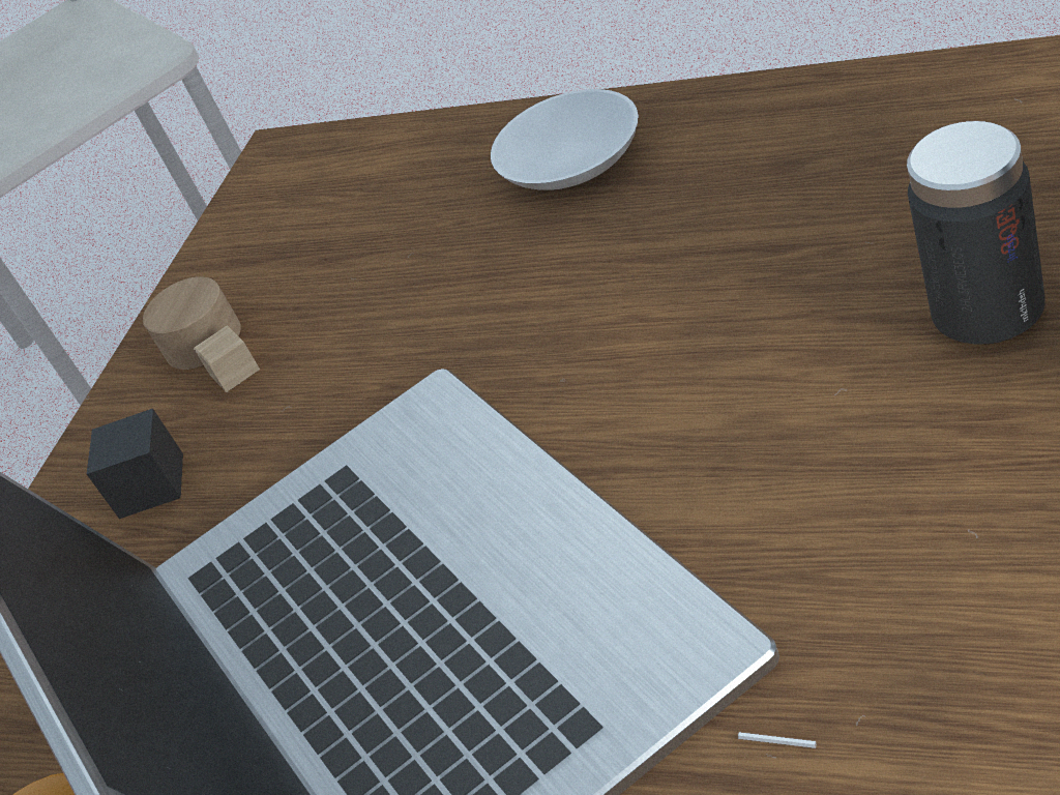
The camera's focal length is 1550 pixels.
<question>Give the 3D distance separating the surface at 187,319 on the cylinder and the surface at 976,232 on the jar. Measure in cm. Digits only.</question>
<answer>52</answer>
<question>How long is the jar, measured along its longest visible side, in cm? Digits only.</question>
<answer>11.8</answer>
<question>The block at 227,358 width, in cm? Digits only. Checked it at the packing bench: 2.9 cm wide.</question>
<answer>2.9</answer>
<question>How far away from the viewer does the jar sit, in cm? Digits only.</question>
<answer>76.8</answer>
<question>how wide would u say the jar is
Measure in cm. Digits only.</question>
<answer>5.9</answer>
